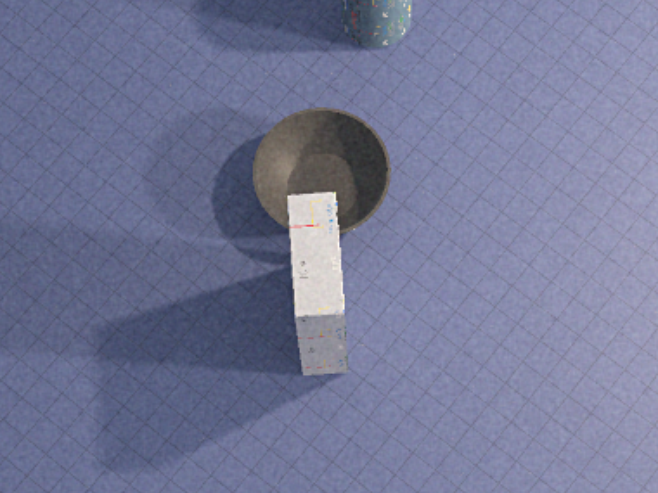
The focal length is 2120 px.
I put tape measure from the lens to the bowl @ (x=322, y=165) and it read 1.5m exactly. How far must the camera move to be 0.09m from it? 1.41m.
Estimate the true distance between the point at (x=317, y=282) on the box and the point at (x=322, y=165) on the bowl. 0.19m.
